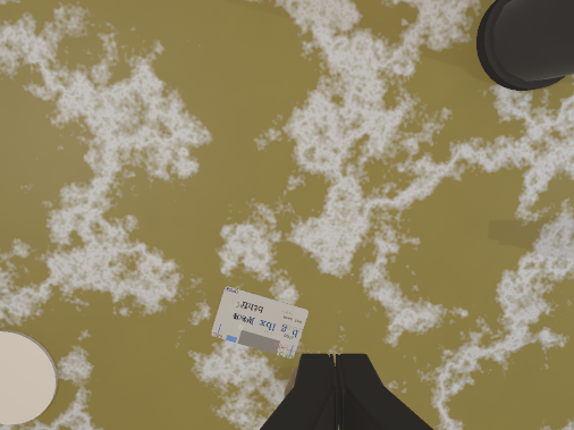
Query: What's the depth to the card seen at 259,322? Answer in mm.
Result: 458
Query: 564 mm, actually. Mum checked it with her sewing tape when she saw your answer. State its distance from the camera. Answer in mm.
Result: 564
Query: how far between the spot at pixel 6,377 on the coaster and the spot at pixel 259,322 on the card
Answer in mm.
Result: 316
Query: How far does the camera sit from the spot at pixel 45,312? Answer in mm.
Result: 562
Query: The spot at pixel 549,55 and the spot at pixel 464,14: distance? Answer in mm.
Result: 134
